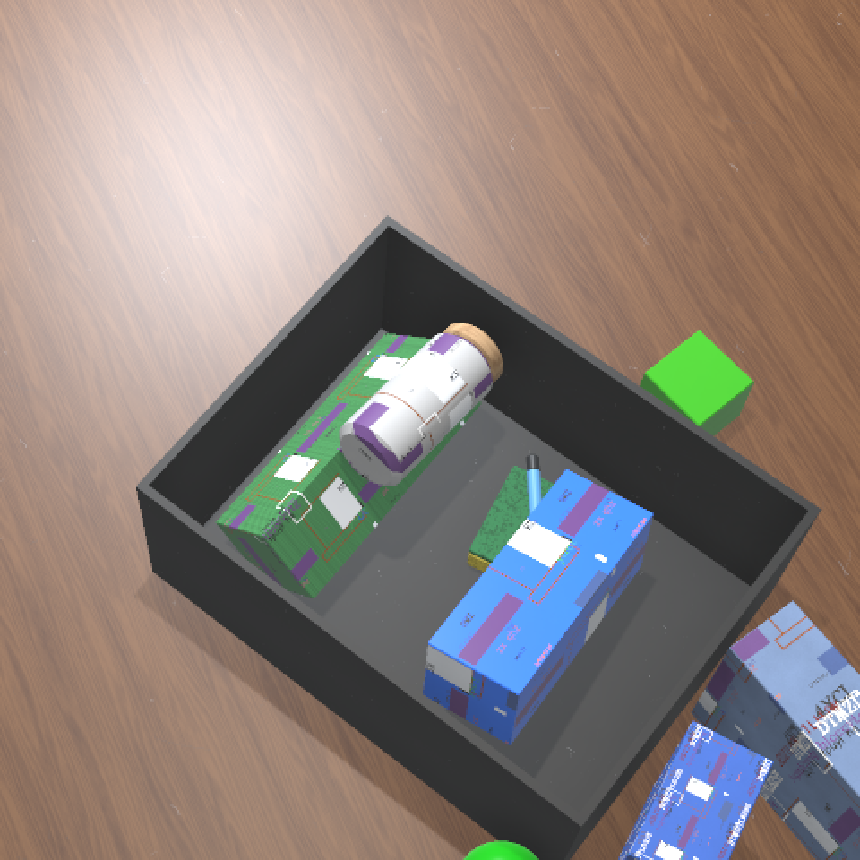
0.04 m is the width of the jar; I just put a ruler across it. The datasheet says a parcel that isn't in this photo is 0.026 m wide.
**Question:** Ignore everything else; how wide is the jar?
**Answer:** 0.04 m

